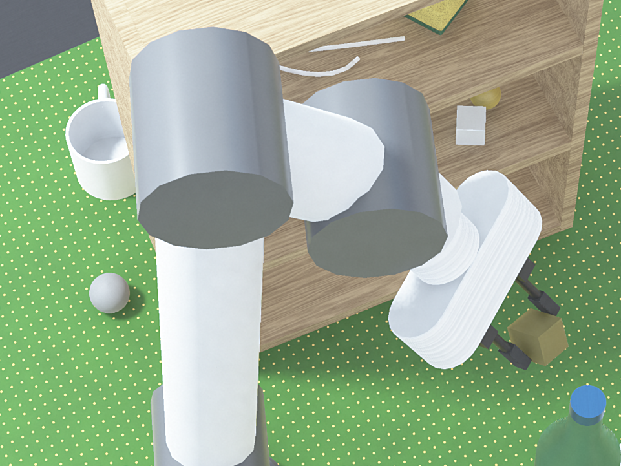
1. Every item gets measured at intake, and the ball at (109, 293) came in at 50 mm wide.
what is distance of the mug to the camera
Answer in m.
2.66 m
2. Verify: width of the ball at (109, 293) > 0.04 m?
yes
